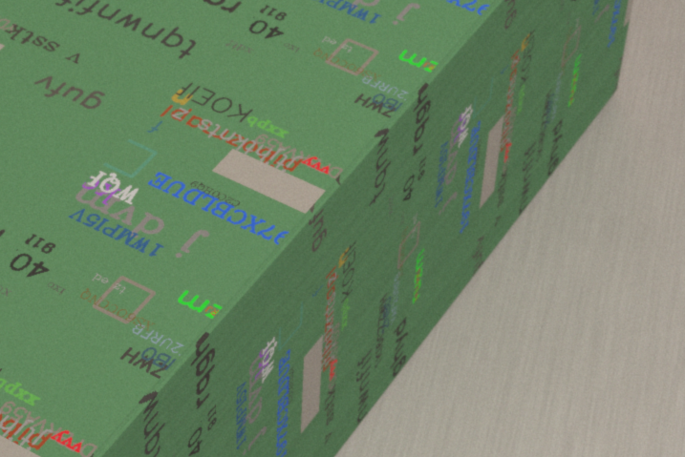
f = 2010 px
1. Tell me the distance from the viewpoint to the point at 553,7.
347 millimetres
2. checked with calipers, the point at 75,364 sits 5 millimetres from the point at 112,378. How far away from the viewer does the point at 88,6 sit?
294 millimetres
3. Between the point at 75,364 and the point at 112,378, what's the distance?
5 millimetres
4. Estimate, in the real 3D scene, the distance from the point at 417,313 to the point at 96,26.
74 millimetres
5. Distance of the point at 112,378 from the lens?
245 millimetres
